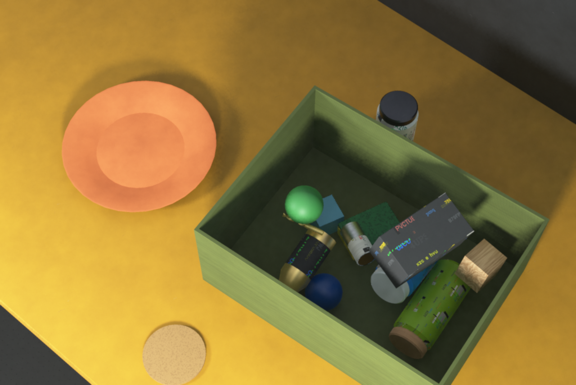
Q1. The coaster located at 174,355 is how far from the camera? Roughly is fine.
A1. It's 5 ft away.

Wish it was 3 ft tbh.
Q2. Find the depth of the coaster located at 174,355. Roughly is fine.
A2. I'd estimate 5 ft.

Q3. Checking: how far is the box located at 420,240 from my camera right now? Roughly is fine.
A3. About 4 ft.

